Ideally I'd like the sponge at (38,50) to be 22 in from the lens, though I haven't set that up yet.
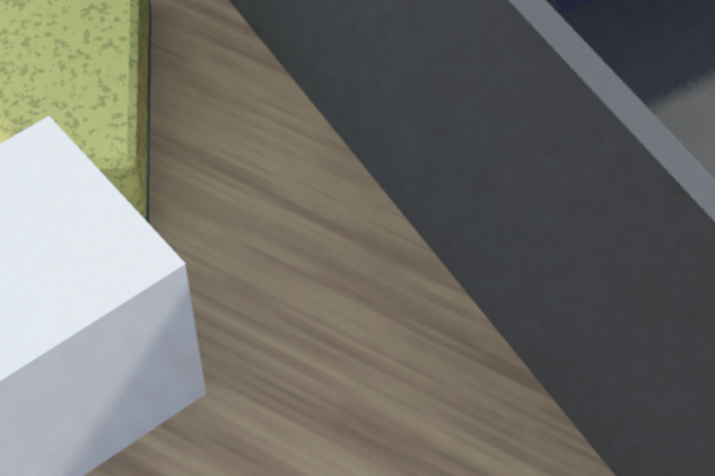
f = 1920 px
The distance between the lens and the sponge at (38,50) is 20 in.
